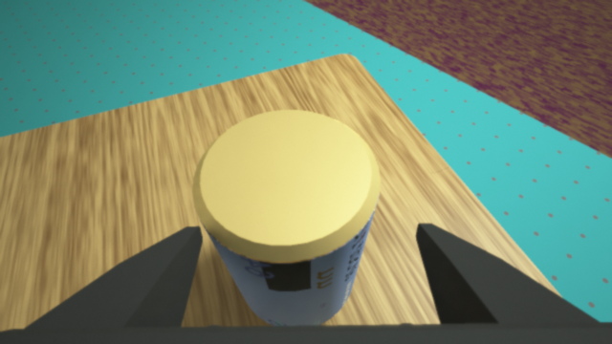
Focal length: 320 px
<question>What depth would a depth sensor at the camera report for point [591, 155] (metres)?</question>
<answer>Estimated at 0.269 m.</answer>
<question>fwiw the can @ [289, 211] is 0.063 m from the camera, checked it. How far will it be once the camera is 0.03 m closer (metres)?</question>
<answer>That would be 0.033 m.</answer>
